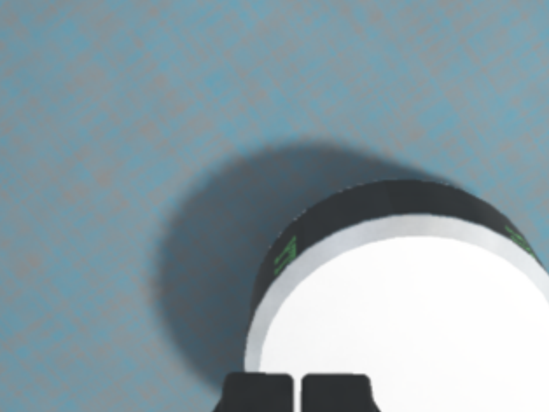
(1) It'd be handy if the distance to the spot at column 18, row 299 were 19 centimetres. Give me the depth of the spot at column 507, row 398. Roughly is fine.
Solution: approx. 22 centimetres
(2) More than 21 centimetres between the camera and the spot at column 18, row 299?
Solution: yes
